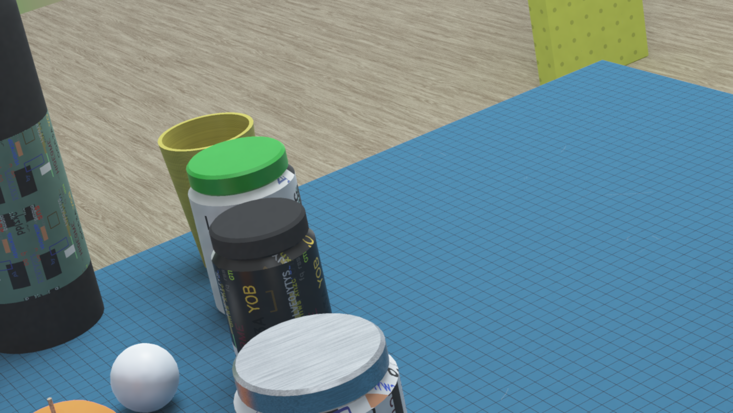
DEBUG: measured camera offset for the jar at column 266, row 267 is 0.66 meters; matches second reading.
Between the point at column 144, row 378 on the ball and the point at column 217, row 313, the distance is 0.1 meters.
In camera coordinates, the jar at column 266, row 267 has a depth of 0.66 meters.
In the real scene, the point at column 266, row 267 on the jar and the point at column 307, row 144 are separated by 2.14 meters, point to point.
